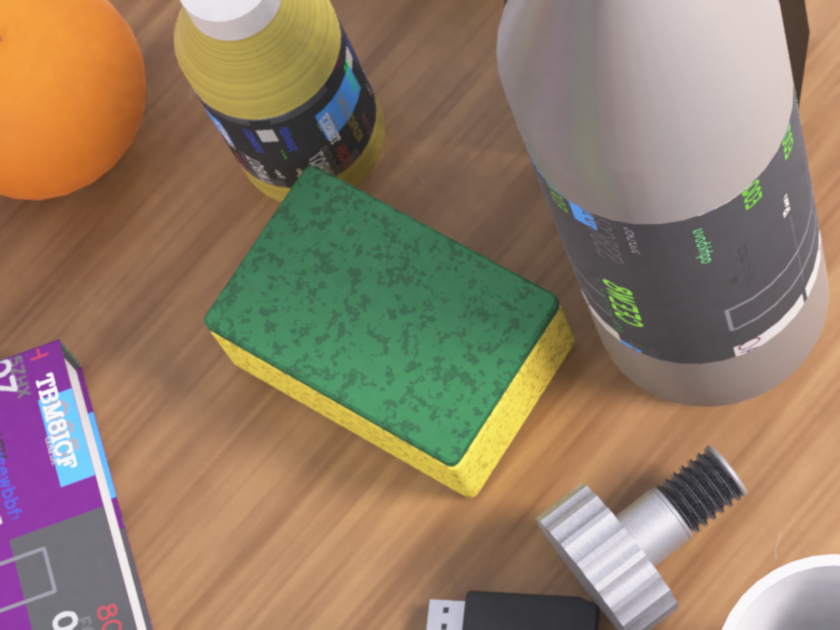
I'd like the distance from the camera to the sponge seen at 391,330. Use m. 0.913 metres
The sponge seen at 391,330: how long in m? 0.103 metres
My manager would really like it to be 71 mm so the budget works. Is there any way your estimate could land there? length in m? 0.103 metres
